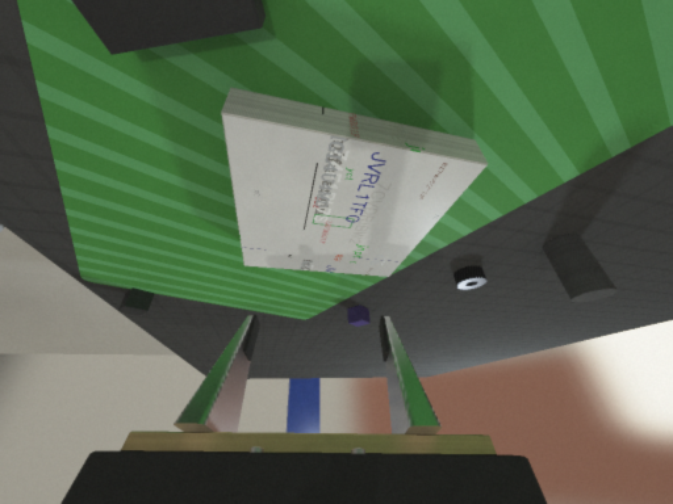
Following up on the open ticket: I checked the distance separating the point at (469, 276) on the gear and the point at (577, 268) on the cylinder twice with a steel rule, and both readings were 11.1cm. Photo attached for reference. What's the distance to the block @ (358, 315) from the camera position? 46.8cm
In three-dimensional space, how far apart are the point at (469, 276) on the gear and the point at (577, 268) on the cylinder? 11.1cm
